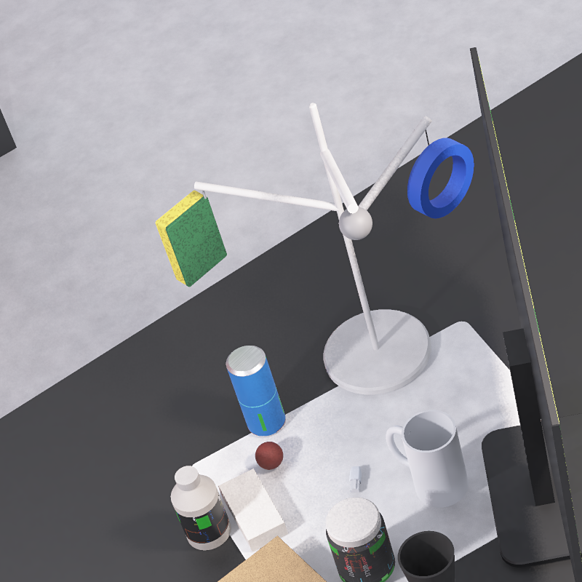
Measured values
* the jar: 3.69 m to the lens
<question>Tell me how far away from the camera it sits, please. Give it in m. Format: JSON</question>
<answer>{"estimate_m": 3.69}</answer>
